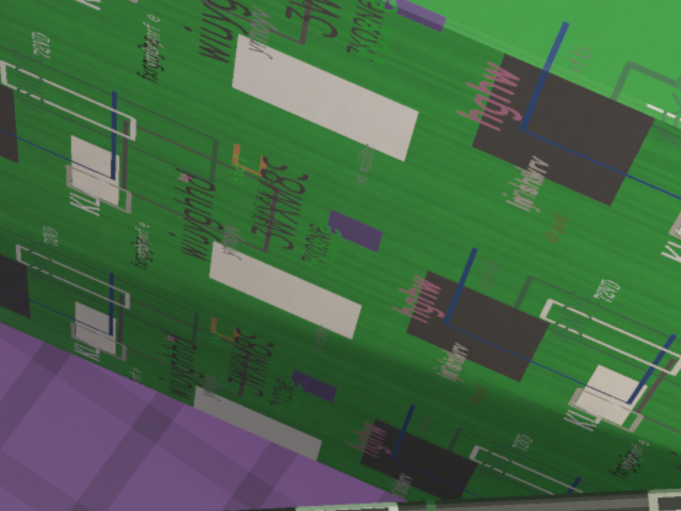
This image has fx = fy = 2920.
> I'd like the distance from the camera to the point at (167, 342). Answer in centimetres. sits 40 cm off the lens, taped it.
40
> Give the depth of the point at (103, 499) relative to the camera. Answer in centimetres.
42.1
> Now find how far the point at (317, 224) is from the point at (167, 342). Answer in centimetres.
7.4
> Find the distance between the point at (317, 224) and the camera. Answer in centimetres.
33
